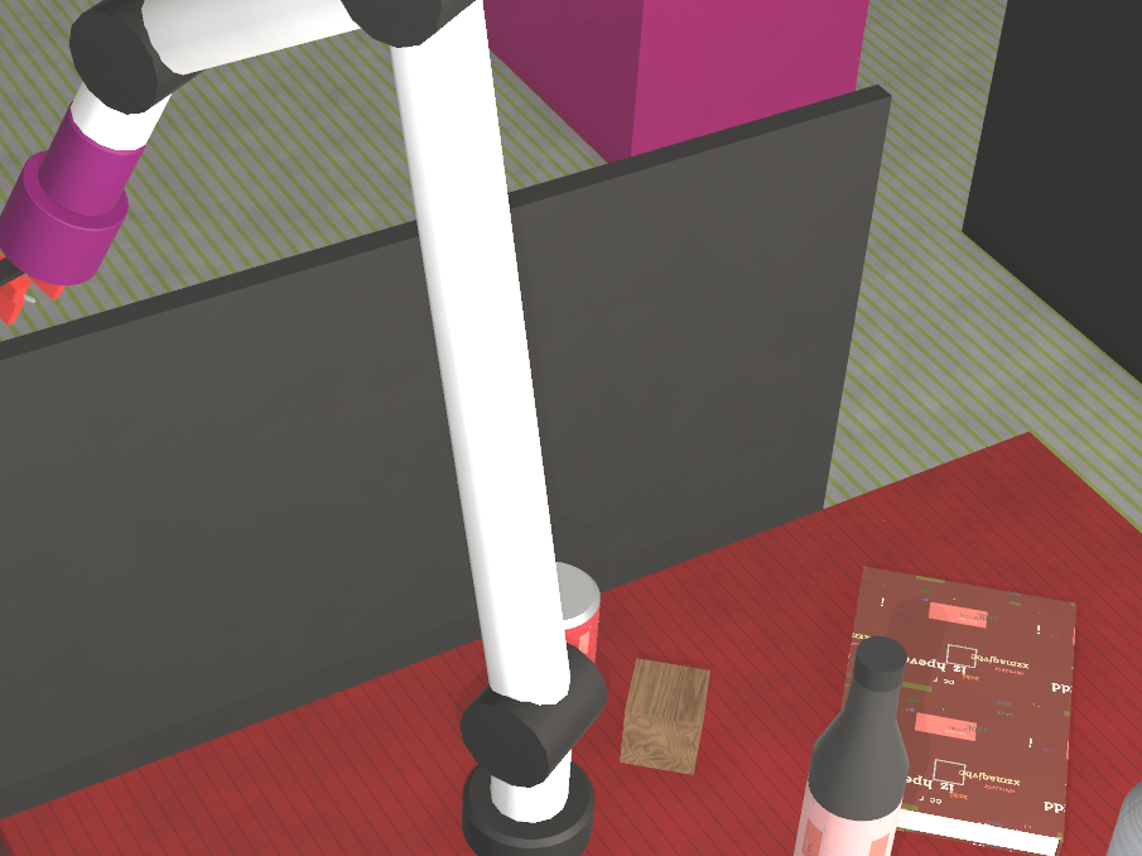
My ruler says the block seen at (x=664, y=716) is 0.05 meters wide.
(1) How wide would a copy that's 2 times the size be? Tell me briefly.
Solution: That comes to 0.1 meters.
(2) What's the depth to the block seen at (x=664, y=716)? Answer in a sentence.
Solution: Measured from the camera, the block seen at (x=664, y=716) is 1.51 meters away.
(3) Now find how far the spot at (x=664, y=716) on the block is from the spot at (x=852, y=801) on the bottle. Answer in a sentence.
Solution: From the spot at (x=852, y=801) on the bottle to the spot at (x=664, y=716) on the block it is 0.18 meters.
